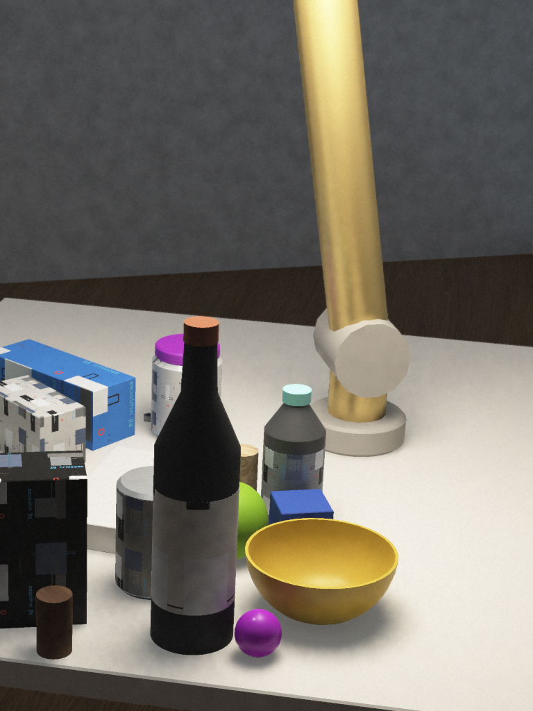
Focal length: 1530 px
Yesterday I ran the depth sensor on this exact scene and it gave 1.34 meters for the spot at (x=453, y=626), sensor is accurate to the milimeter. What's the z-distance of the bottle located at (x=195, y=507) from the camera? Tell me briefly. 1.23 meters from the camera.
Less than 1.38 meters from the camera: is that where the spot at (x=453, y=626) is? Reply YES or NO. YES
